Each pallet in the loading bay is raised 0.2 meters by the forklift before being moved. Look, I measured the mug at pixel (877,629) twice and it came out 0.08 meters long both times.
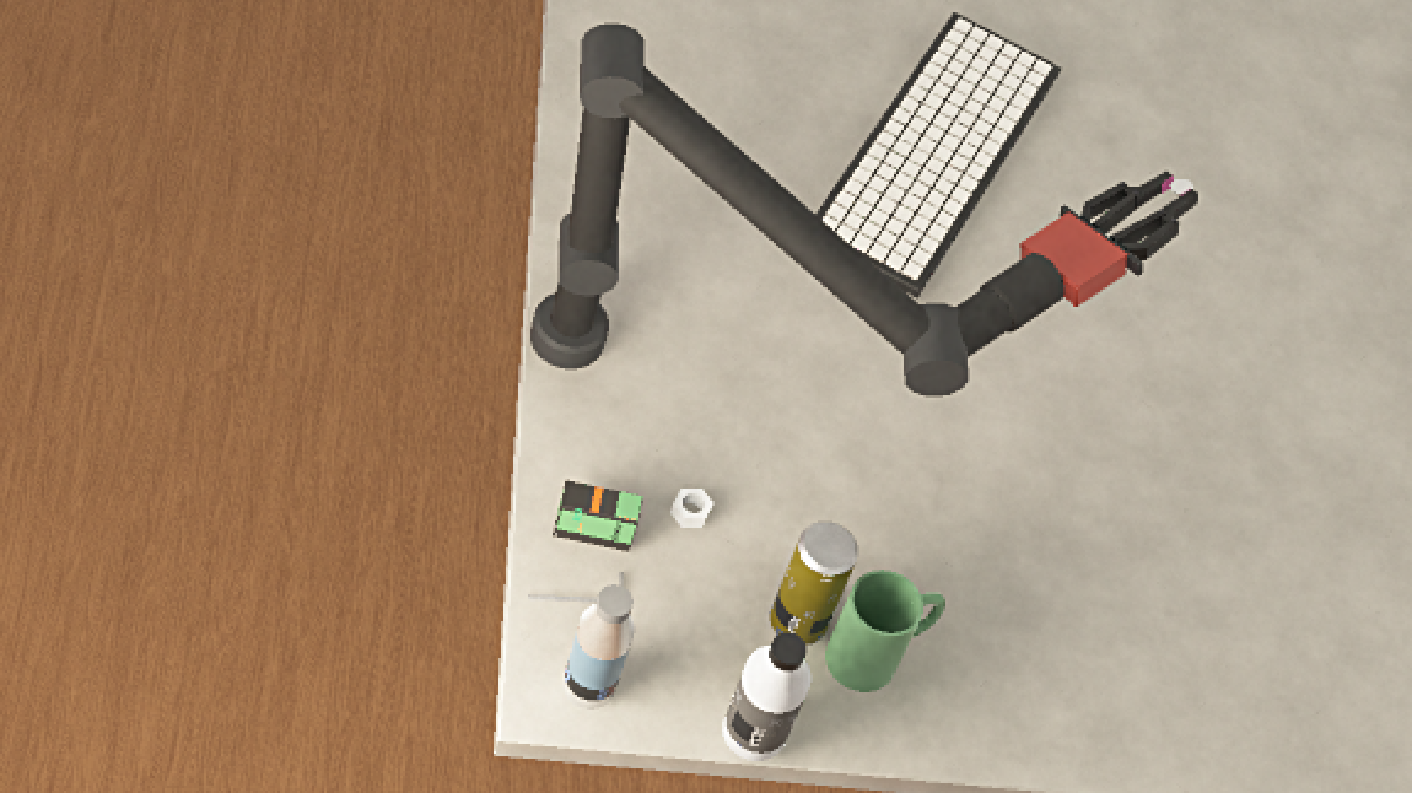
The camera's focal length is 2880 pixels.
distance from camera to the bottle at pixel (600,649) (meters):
1.78
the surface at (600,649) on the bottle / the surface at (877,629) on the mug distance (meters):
0.22
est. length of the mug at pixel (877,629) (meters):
0.08
